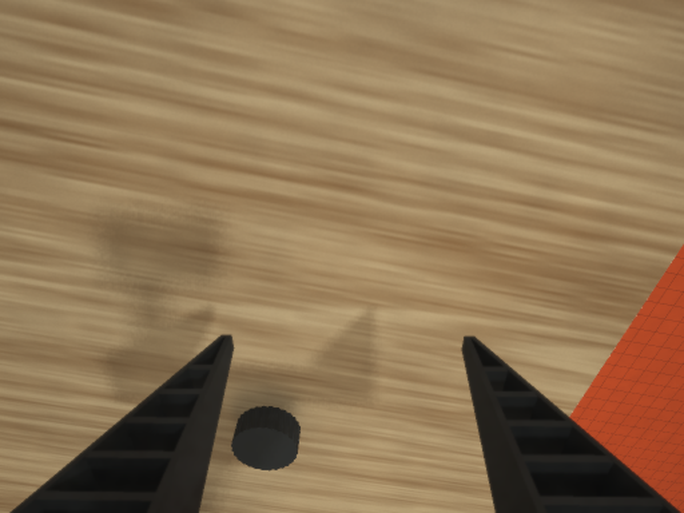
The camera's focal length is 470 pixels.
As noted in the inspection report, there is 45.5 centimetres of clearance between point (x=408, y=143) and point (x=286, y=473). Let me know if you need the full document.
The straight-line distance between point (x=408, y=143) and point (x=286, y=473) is 45.5 centimetres.
